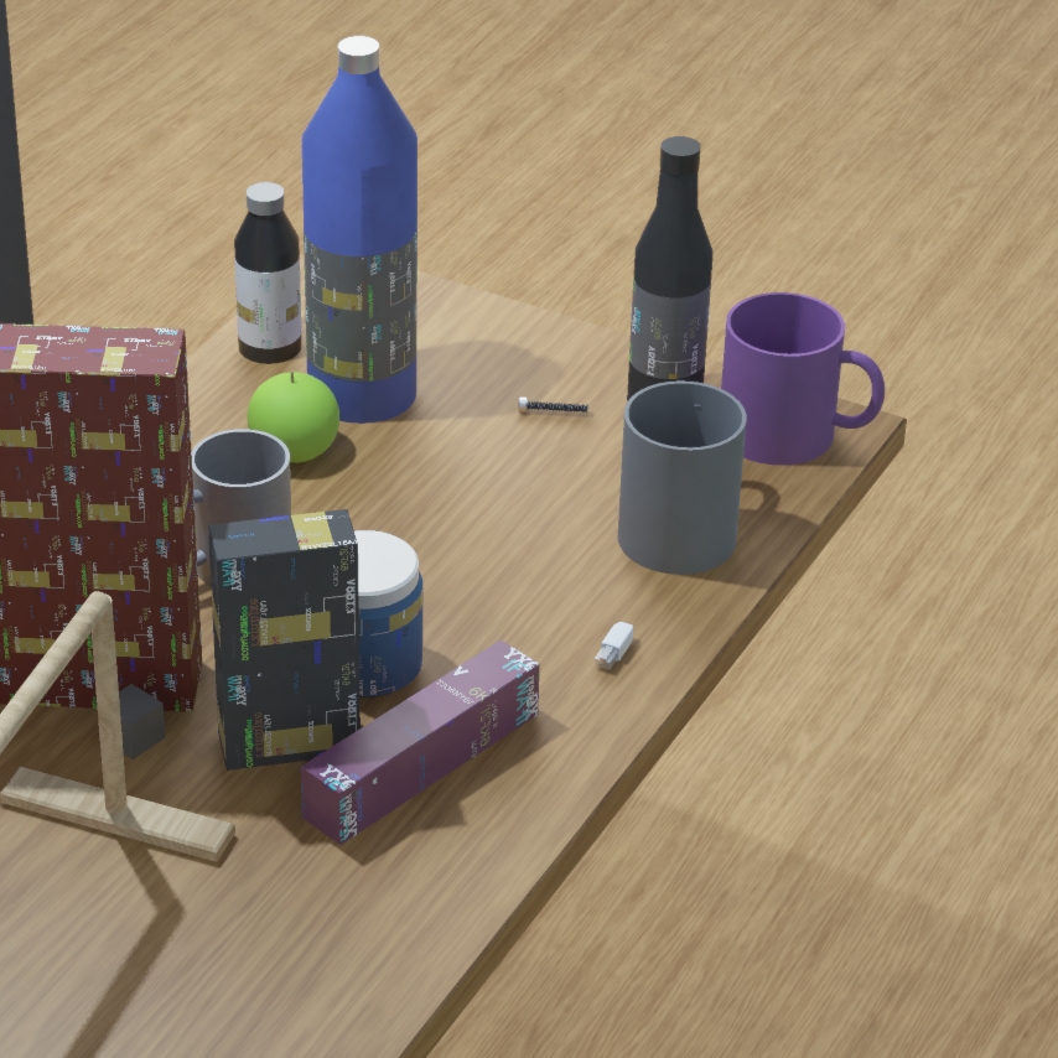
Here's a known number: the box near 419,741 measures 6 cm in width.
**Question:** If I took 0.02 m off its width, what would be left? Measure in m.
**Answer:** 0.04 m

